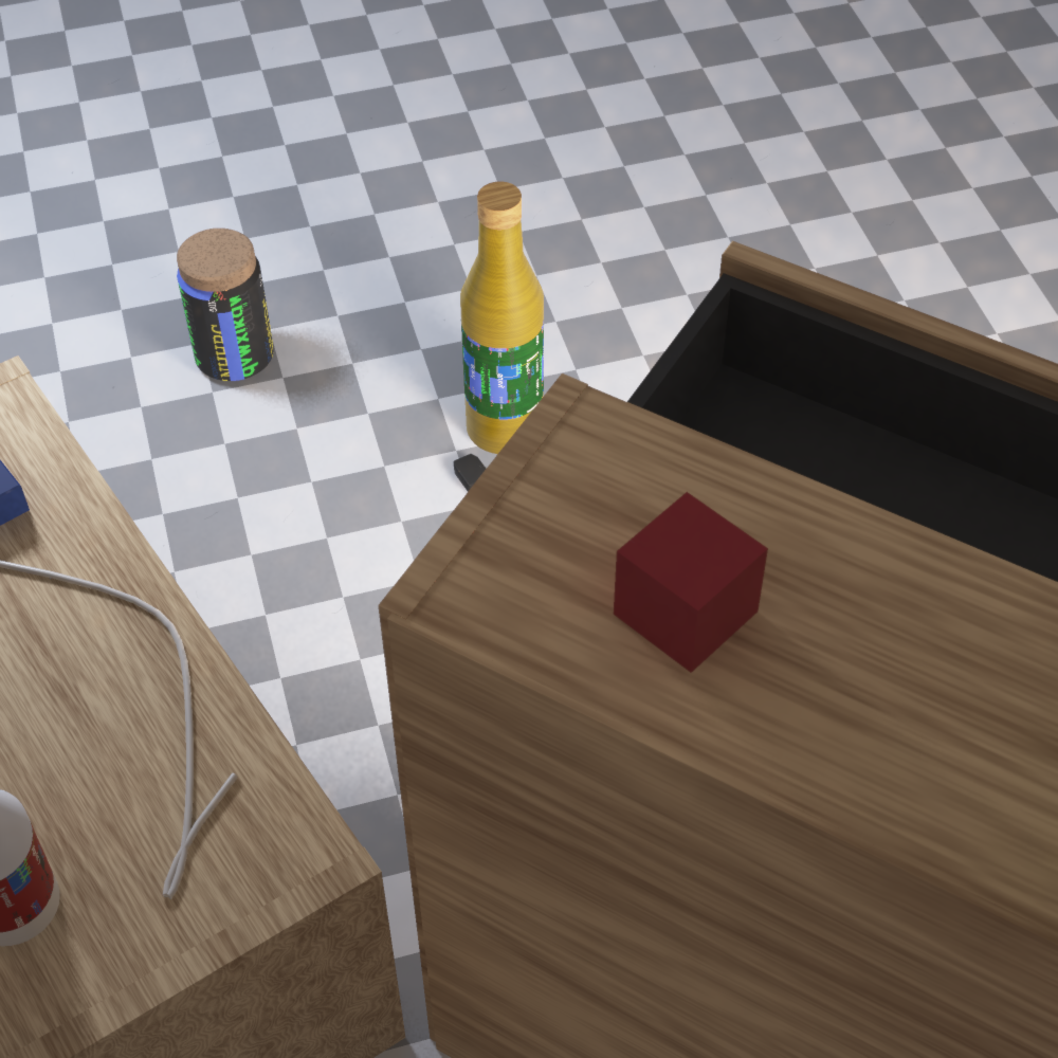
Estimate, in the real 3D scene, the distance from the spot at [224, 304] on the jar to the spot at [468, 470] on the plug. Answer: 22 cm.
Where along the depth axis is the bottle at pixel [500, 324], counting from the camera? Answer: 126 cm.
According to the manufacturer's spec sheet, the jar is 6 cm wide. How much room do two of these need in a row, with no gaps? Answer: 12 cm.
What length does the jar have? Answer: 12 cm.
